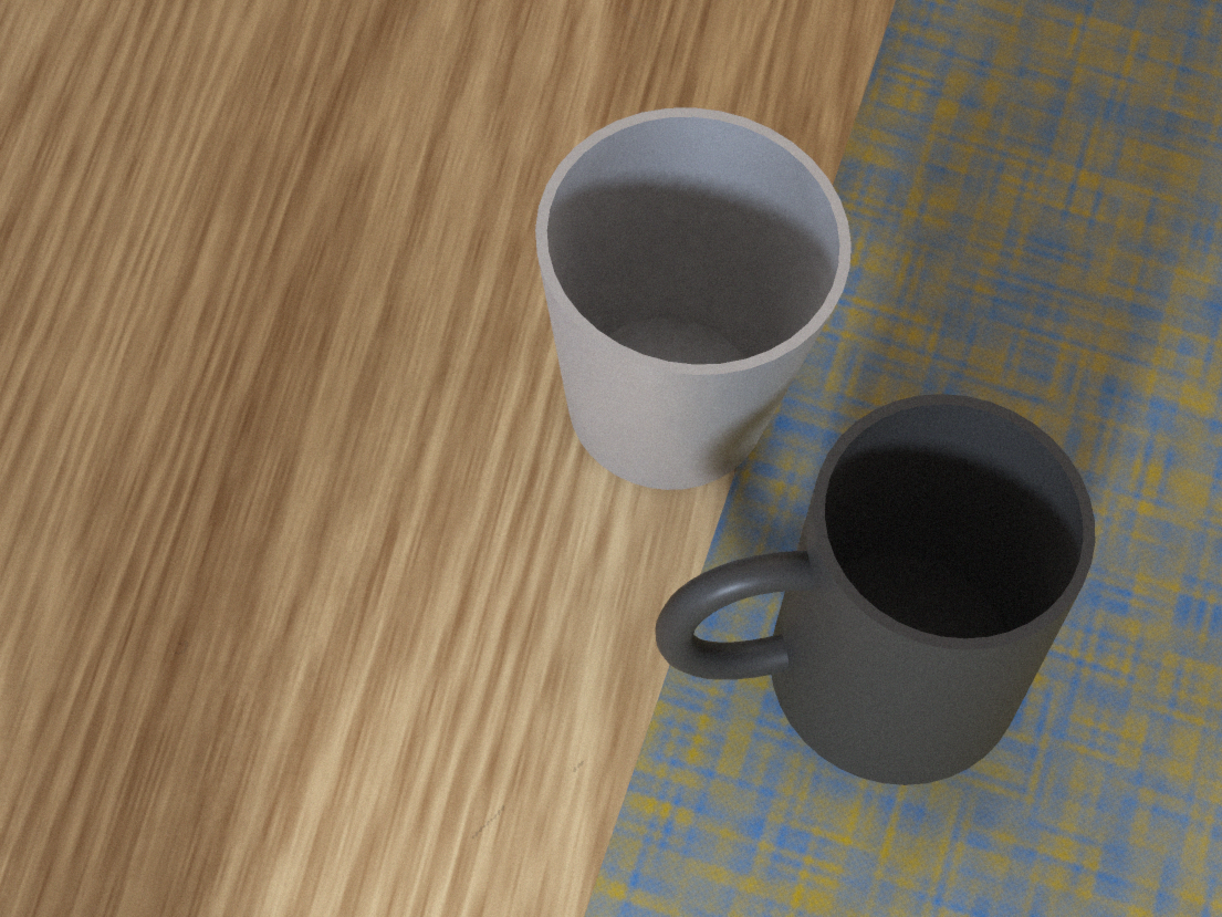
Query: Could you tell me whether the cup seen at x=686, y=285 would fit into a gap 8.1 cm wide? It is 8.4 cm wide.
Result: No
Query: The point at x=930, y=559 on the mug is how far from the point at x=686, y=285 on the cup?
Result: Approximately 11.2 cm
